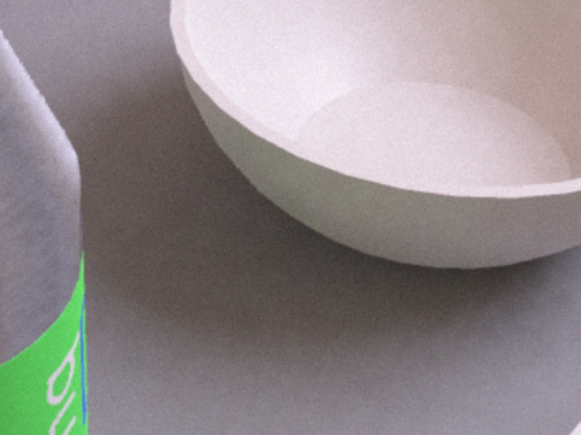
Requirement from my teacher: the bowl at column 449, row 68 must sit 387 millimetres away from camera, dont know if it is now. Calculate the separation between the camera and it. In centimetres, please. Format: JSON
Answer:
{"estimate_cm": 37.5}
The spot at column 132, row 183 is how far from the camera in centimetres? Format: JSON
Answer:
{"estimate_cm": 34.8}
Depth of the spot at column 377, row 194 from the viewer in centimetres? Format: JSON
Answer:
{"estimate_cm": 28.9}
